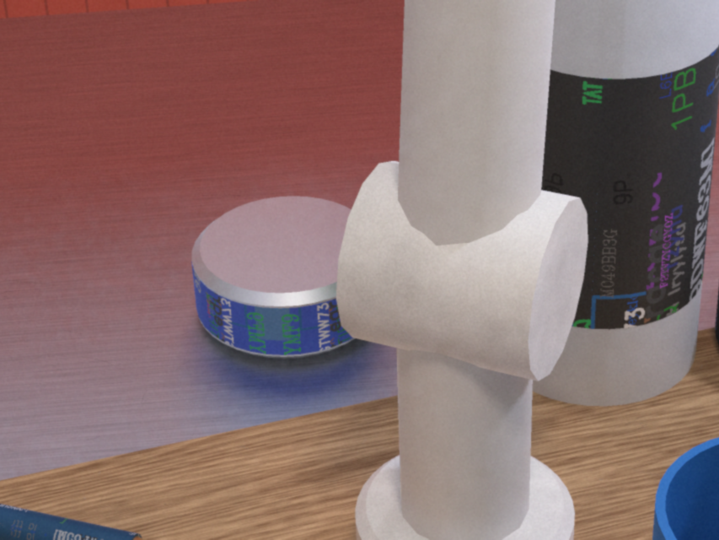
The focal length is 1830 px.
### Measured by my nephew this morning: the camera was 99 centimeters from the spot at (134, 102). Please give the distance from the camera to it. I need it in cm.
99 cm

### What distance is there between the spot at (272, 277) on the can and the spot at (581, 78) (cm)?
17.9 cm

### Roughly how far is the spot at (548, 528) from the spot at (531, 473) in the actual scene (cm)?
3 cm

